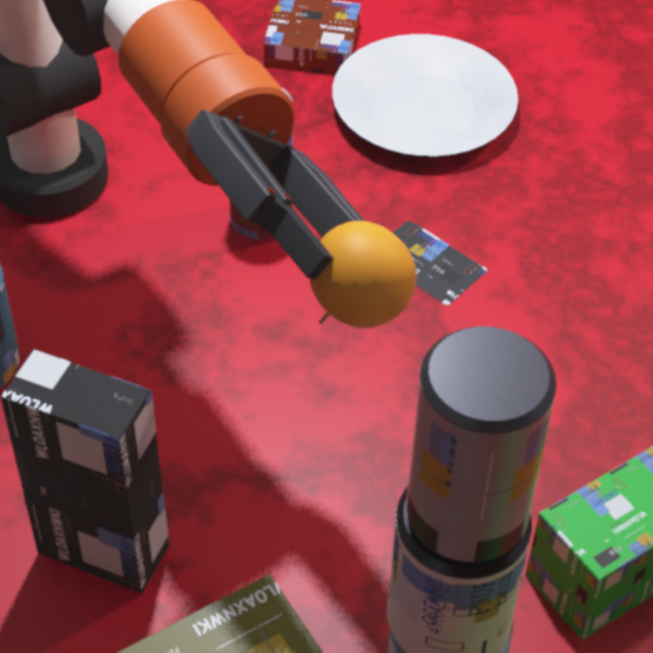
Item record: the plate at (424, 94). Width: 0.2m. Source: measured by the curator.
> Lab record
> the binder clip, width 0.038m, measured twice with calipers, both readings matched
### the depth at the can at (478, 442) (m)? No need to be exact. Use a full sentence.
The distance from the camera to the can at (478, 442) is 0.85m.

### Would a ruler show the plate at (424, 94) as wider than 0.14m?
yes

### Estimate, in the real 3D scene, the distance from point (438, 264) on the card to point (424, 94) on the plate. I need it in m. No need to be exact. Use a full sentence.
The Euclidean distance from point (438, 264) on the card to point (424, 94) on the plate measures 0.26m.

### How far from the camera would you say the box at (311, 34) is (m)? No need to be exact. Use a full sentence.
Measured from the camera, the box at (311, 34) is 1.67m away.

